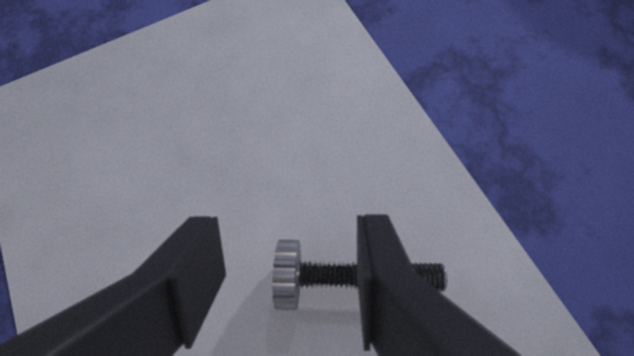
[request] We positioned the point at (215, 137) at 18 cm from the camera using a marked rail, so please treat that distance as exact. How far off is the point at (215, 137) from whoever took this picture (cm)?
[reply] 18 cm
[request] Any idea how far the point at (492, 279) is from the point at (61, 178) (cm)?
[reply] roughly 21 cm
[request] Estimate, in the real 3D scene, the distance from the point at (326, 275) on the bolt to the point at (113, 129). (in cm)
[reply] roughly 14 cm
